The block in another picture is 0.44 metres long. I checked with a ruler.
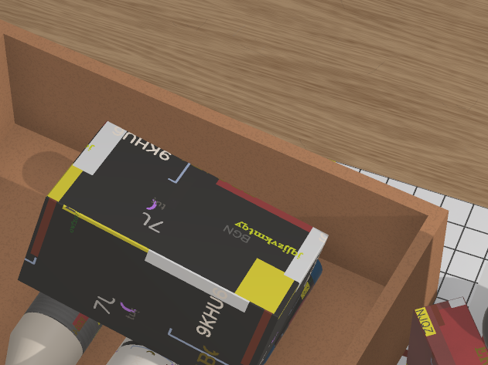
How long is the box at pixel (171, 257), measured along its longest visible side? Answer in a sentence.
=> That's around 0.19 metres.
